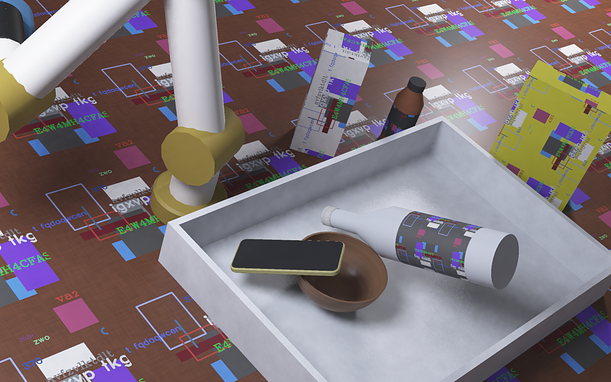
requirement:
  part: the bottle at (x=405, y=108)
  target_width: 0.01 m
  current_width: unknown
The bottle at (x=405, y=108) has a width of 0.05 m.
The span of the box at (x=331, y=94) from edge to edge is 0.08 m.
